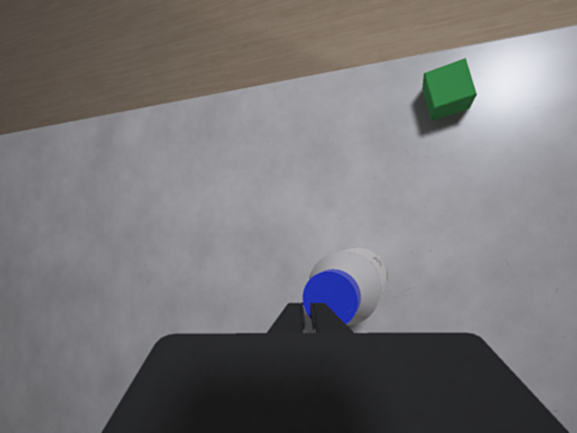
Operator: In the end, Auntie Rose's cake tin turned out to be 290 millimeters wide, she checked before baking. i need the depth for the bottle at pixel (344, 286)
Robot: Roughly 168 millimeters.
